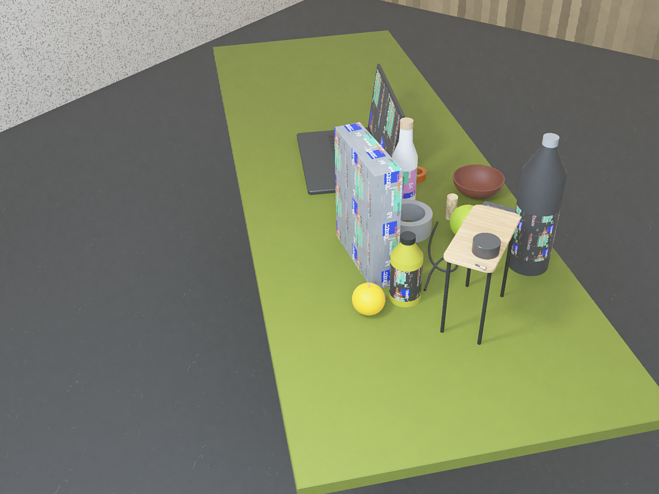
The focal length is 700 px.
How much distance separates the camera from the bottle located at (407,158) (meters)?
1.62 meters
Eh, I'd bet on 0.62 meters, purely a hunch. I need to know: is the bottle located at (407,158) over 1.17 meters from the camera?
yes
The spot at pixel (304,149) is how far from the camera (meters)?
1.94 meters
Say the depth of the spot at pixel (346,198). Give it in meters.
1.5 meters
